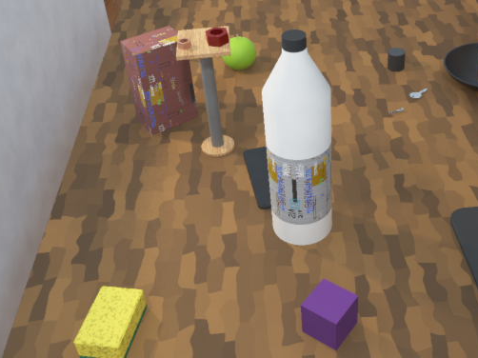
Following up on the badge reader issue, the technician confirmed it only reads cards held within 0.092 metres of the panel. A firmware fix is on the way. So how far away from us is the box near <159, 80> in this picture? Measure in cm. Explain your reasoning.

True size ~ 10.7 cm
Endpoints: (131, 87), (190, 73)
Size in pixels = sqrt((190 - 131)**2 + (87 - 73)**2) = 61 px
Focal length ~ 630 px
Distance = focal length * true size / size in pixels = 630 * 10.7 / 61 = 110.5 cm
